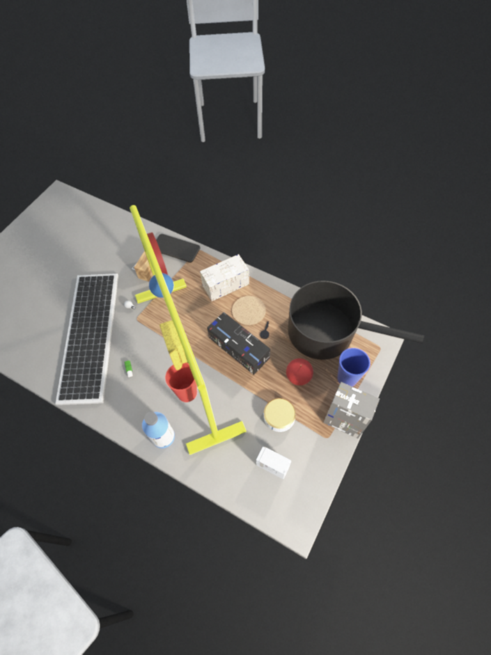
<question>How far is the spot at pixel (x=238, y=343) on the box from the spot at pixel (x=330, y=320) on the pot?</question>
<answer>302 mm</answer>
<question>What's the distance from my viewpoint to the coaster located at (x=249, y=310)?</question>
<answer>1385 mm</answer>
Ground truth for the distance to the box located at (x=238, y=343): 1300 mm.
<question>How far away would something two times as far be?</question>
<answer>2600 mm</answer>
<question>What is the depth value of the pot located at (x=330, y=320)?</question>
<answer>1405 mm</answer>
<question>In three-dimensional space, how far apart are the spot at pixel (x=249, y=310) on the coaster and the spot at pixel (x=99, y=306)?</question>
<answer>476 mm</answer>
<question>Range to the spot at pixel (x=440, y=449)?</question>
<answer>2069 mm</answer>
